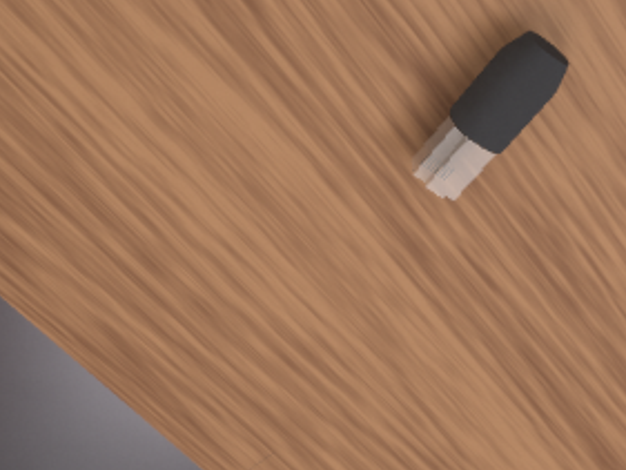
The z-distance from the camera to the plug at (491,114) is 8.9 inches.
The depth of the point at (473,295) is 10.5 inches.
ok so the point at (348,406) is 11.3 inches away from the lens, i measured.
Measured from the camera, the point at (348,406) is 11.3 inches away.
